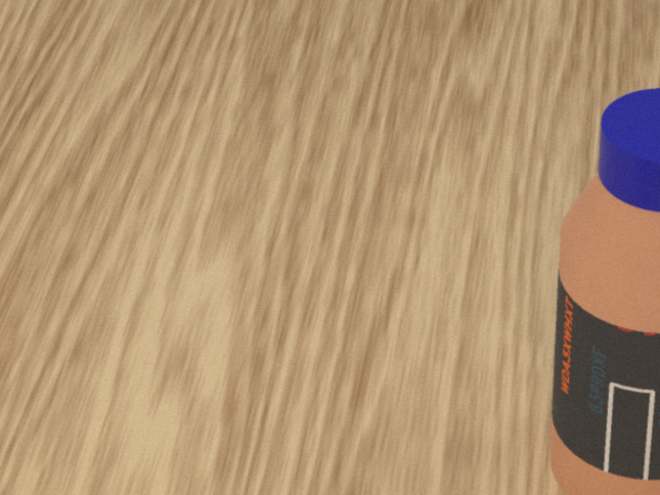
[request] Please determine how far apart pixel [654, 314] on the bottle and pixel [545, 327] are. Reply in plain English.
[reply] I get 0.1 m.
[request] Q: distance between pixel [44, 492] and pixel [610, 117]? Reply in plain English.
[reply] ~0.166 m
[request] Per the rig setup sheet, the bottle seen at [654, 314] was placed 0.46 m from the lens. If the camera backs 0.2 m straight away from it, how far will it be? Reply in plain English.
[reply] It works out to 0.66 m.
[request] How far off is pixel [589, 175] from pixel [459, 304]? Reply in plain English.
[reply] 0.072 m
